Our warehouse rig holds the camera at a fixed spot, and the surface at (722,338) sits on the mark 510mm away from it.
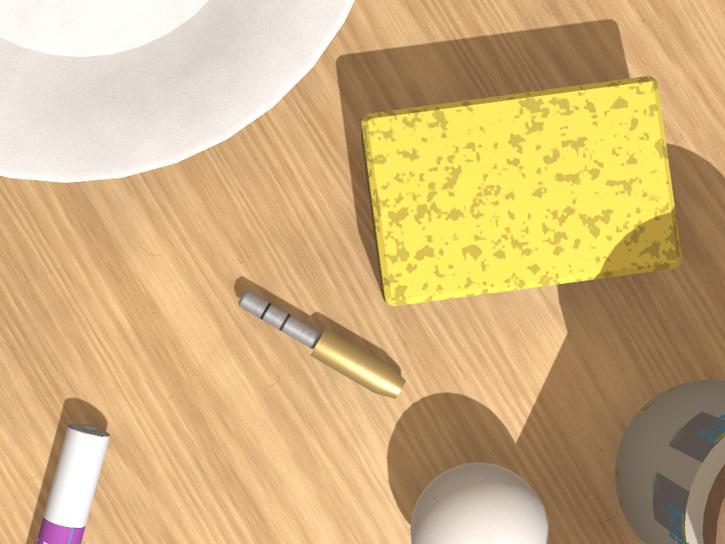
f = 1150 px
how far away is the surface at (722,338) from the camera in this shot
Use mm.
510

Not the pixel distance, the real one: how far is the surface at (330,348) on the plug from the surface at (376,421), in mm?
41

